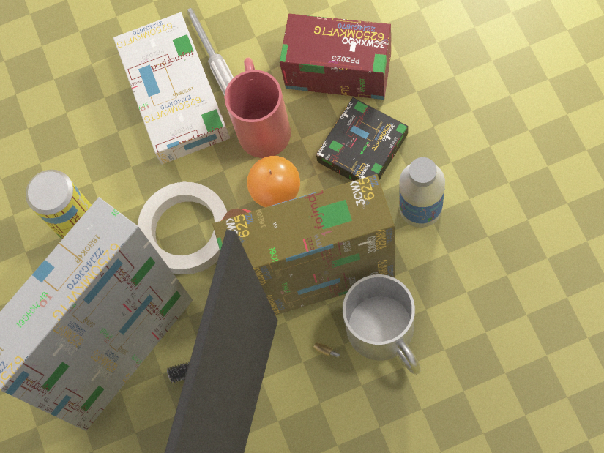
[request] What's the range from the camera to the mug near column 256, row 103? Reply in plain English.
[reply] Around 131.2 centimeters.
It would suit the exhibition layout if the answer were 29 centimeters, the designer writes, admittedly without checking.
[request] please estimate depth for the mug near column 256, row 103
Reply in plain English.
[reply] It's 131.2 centimeters away.
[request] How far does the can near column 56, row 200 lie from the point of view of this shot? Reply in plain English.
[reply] It's roughly 117.6 centimeters from the lens.
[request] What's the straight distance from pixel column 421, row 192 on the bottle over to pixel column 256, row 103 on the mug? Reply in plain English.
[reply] My estimate is 25.6 centimeters.
